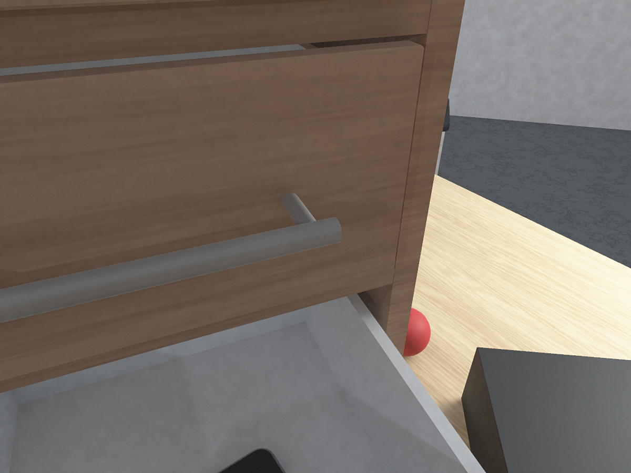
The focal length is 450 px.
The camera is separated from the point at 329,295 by 10.7 in.
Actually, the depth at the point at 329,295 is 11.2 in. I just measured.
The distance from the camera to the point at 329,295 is 11.2 in.
